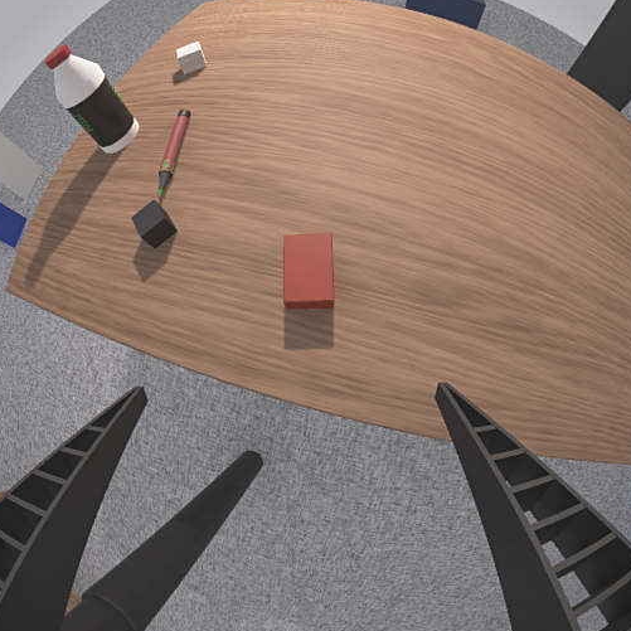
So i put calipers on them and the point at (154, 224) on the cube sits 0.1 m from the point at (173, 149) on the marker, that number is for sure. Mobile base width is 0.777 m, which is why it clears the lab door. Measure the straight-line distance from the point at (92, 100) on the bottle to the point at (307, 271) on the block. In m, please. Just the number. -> 0.297
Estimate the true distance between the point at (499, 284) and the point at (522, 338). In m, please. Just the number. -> 0.052
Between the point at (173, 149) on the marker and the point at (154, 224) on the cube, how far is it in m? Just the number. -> 0.1
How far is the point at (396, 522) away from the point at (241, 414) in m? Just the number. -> 0.655
